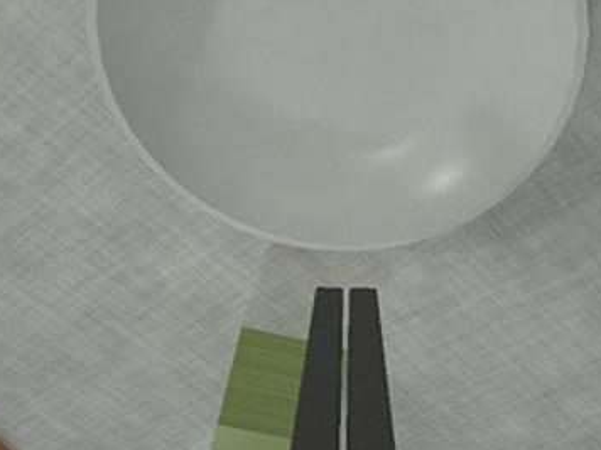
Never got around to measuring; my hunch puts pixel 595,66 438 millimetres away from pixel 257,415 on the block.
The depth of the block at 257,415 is 267 millimetres.
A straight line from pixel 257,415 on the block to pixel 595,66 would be 184 millimetres long.
